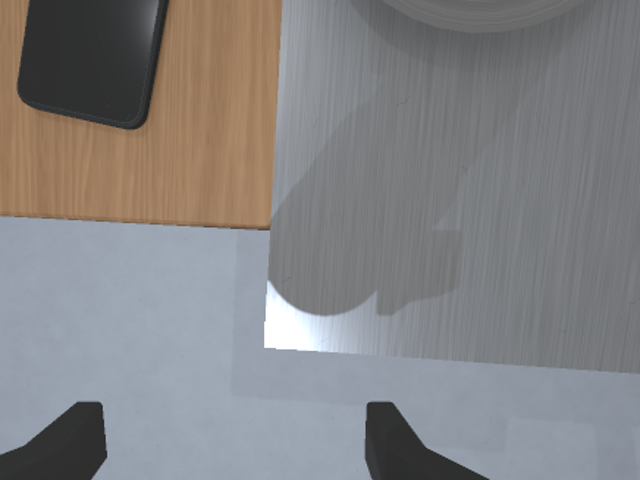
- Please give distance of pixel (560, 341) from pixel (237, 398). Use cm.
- 87.9 cm.
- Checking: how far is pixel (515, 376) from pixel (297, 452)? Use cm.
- 57.8 cm.
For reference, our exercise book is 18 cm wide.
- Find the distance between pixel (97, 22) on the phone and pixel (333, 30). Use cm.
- 11.9 cm.
